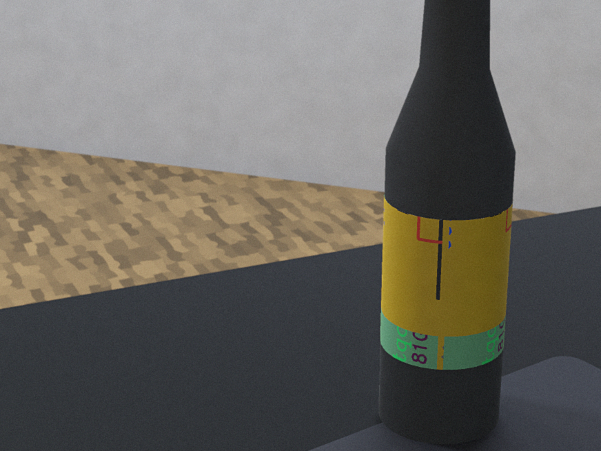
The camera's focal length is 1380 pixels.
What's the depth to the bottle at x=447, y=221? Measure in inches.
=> Approx. 24.2 inches
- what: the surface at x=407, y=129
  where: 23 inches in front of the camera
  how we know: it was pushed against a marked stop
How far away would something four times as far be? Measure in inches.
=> 92 inches
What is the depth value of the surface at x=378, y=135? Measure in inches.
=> Approx. 124.9 inches
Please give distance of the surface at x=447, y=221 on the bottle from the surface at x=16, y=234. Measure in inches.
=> Approx. 97.5 inches
